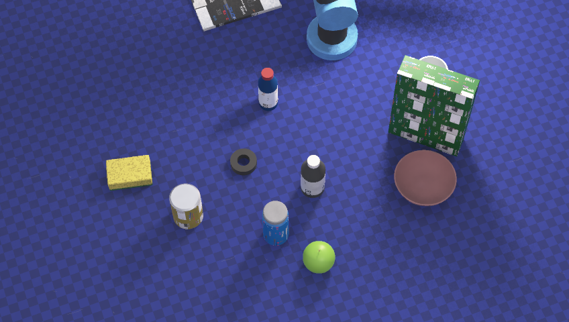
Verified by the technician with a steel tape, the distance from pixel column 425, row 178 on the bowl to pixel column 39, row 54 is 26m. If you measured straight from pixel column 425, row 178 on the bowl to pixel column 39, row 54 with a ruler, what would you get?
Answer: Roughly 1.08m. The 26m figure must have the wrong number or unit.
